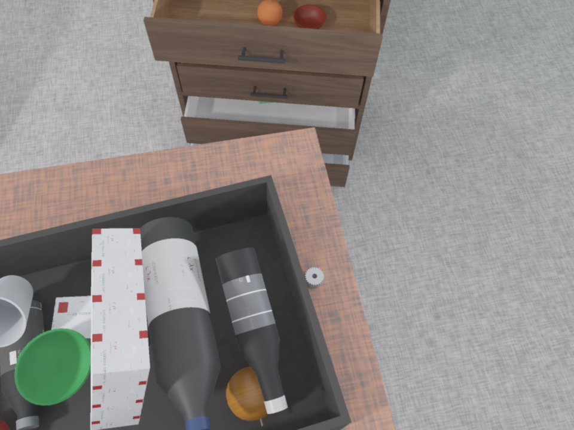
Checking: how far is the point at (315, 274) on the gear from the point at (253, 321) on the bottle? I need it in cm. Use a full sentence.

As the crow flies, the point at (315, 274) on the gear to the point at (253, 321) on the bottle is 20.2 centimeters.

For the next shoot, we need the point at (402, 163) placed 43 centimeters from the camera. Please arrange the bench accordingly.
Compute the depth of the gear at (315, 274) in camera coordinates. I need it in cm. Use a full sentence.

Along the camera's viewing axis, the gear at (315, 274) is 89.4 centimeters out.

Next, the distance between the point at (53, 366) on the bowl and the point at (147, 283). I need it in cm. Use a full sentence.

The 3D distance between the point at (53, 366) on the bowl and the point at (147, 283) comes to 19.3 centimeters.

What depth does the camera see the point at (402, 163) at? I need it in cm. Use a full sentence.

The depth of the point at (402, 163) is 183.7 centimeters.

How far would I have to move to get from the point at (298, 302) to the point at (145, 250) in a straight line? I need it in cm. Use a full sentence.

The straight-line distance between the point at (298, 302) and the point at (145, 250) is 25.4 centimeters.

